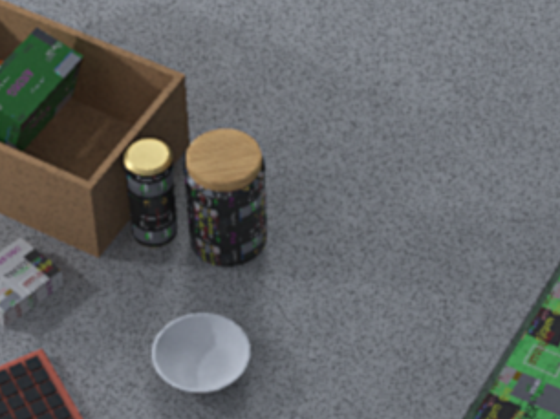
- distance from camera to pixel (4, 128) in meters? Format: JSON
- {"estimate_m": 2.52}
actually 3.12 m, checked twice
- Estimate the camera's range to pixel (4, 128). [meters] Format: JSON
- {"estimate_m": 3.12}
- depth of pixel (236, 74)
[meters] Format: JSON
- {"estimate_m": 3.37}
